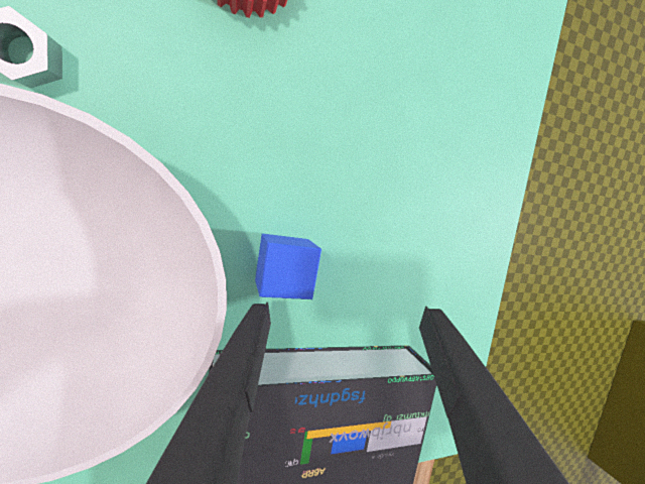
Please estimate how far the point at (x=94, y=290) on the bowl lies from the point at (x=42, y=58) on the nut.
8.6 centimeters
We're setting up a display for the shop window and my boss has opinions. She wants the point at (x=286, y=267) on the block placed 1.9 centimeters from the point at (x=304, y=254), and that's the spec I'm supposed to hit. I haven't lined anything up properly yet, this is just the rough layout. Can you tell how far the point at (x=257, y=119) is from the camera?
13.3 centimeters
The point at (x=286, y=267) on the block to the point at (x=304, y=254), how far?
1 centimeter
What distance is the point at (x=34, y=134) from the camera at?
9.6 centimeters
